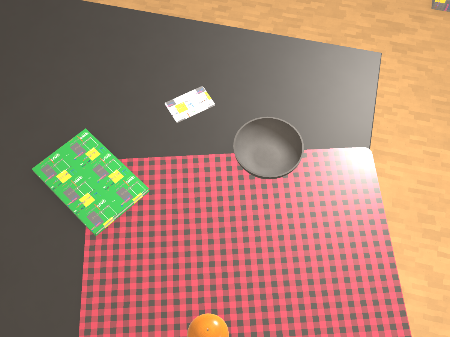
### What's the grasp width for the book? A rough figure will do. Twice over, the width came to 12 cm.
12 cm

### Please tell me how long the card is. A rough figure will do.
approximately 8 cm

